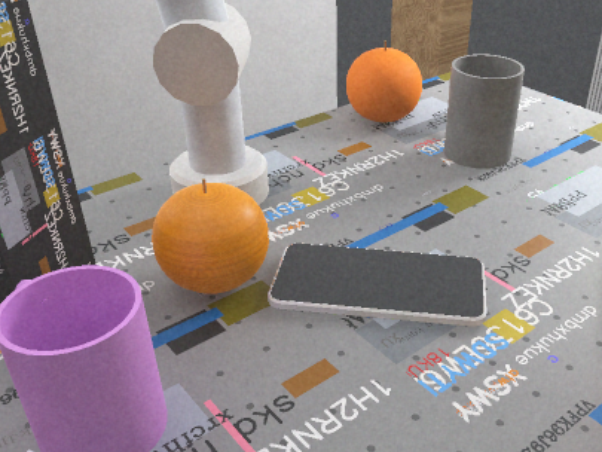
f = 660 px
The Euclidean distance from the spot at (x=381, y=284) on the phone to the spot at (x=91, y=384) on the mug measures 22.2 cm.
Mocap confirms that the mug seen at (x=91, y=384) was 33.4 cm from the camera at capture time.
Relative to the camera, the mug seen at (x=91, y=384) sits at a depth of 33.4 cm.
